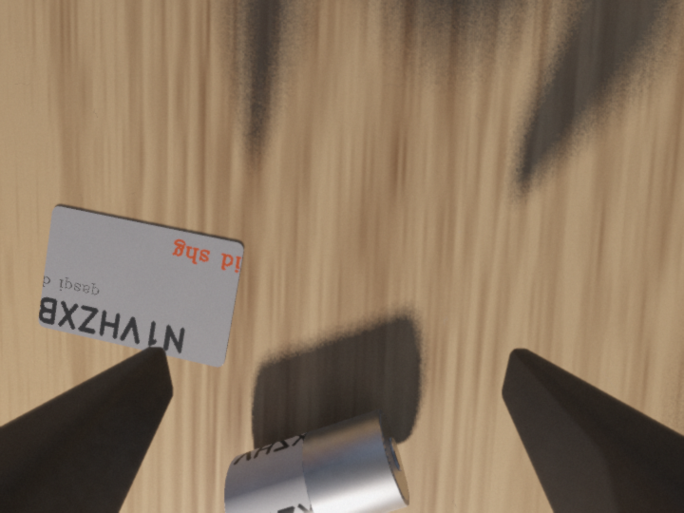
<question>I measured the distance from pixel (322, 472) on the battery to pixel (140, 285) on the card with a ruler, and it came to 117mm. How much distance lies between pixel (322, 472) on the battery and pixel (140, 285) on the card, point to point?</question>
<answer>The 3D distance between pixel (322, 472) on the battery and pixel (140, 285) on the card comes to 117mm.</answer>
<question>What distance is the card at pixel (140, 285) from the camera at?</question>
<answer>The distance between the lens and the card at pixel (140, 285) is 178mm.</answer>
